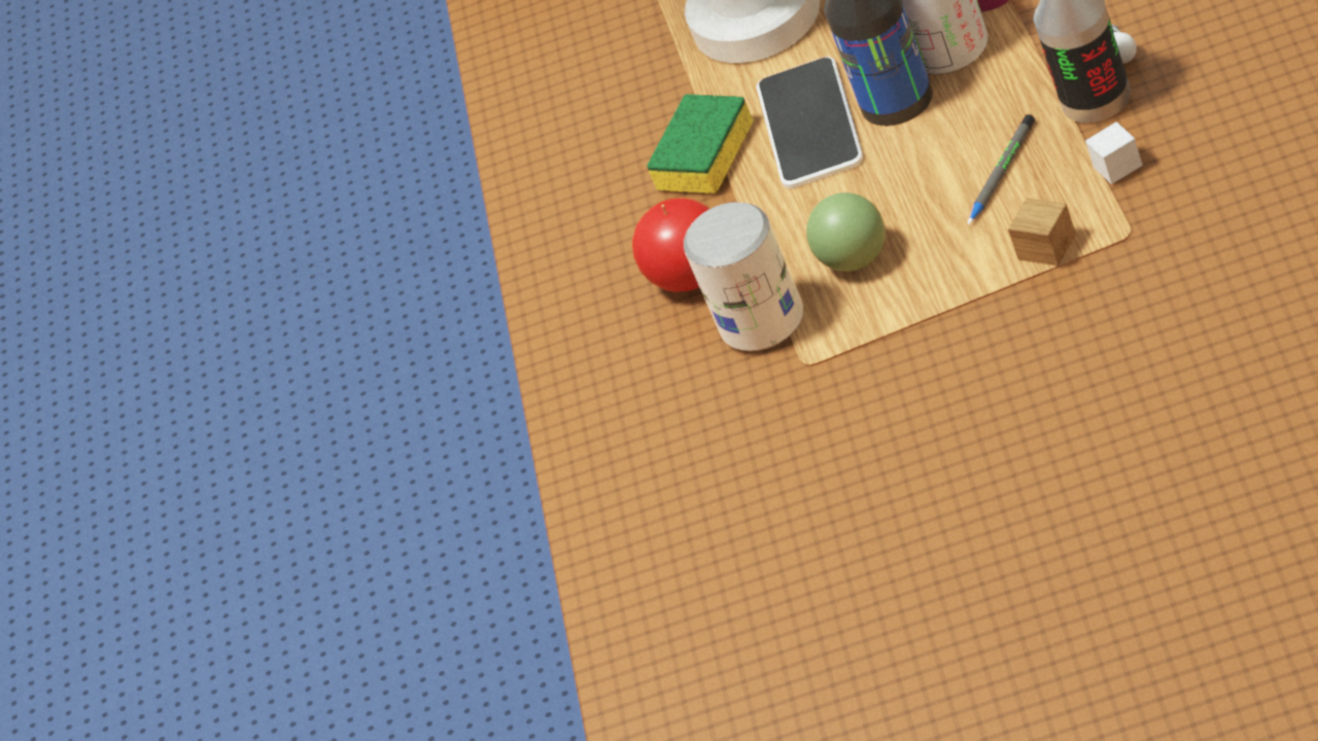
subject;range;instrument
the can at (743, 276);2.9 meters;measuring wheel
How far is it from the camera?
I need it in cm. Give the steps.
Depth ≈ 290.0 cm (as stated)
There's nothing to calculate: the depth is 290.0 cm.
